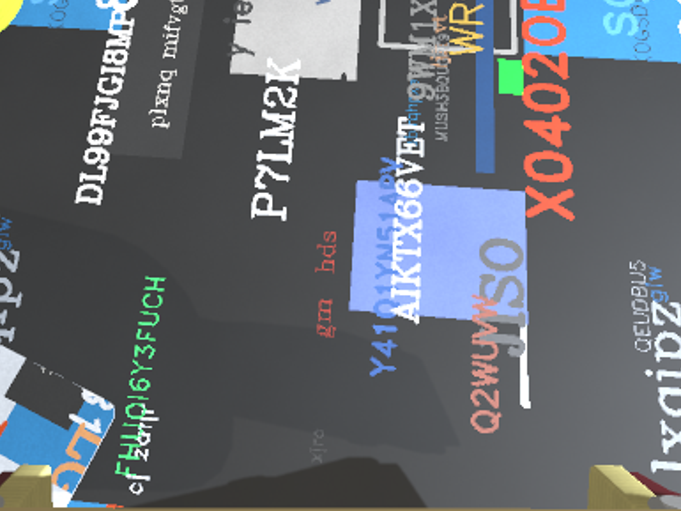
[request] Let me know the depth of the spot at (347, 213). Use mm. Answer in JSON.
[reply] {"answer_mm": 175}
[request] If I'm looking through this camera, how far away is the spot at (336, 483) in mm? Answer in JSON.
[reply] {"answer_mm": 155}
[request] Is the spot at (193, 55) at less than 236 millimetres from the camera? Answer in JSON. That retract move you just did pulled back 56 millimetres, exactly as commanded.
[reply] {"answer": true}
